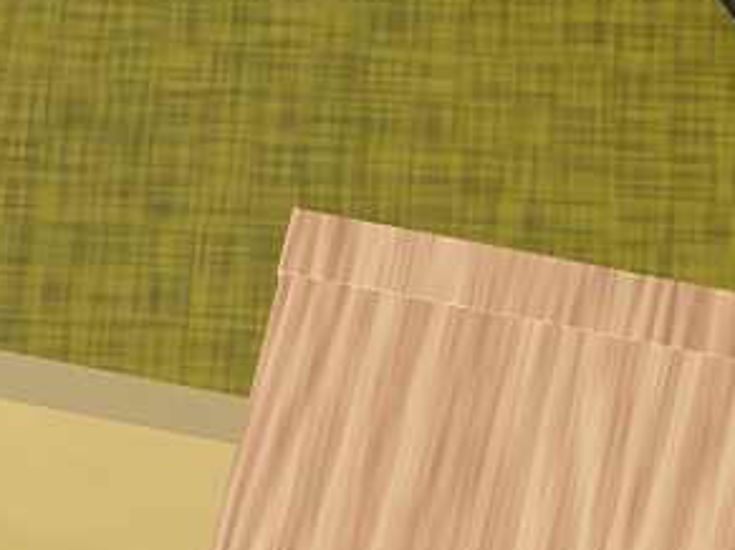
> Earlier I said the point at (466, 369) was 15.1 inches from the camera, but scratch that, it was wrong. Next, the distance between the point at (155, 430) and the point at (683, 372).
3.5 inches
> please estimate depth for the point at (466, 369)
18.4 inches
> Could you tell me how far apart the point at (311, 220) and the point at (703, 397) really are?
2.5 inches
